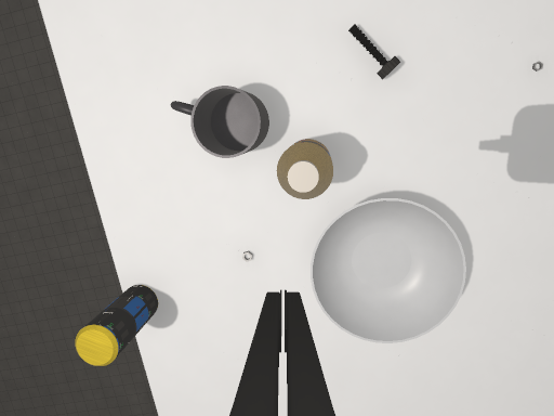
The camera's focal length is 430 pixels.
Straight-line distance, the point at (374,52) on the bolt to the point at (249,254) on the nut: 30 cm.
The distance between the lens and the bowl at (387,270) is 58 cm.
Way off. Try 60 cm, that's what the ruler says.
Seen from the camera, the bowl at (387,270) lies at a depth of 60 cm.
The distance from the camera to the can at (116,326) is 53 cm.
